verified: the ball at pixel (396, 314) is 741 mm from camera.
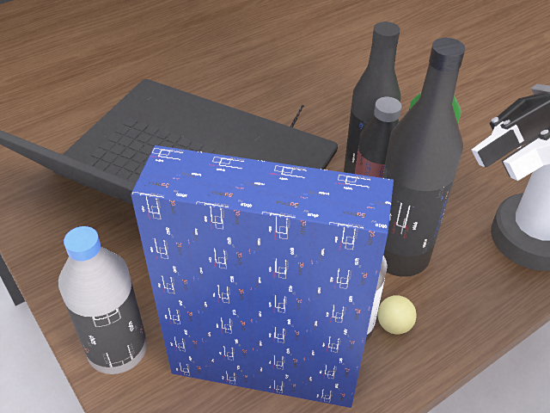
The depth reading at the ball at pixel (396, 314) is 741 mm.
